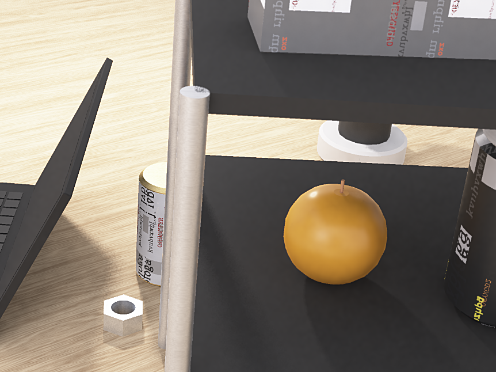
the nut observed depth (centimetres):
106
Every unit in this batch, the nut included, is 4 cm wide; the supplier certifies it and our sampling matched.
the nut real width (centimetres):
4
